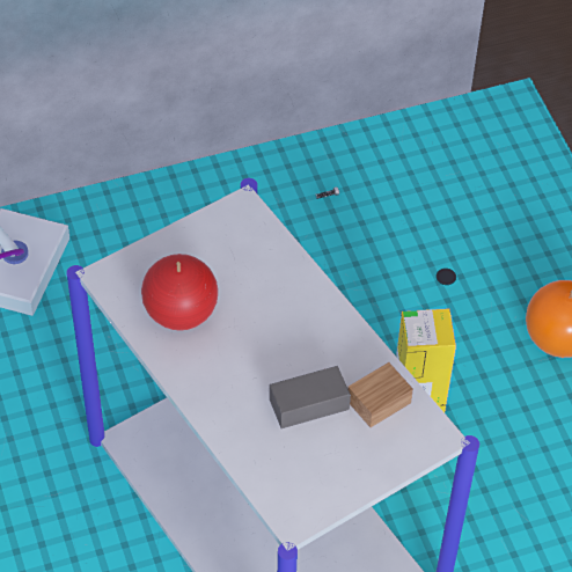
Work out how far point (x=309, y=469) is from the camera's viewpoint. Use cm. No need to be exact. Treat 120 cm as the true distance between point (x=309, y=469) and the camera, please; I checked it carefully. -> 120
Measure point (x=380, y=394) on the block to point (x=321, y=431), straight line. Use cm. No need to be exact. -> 5
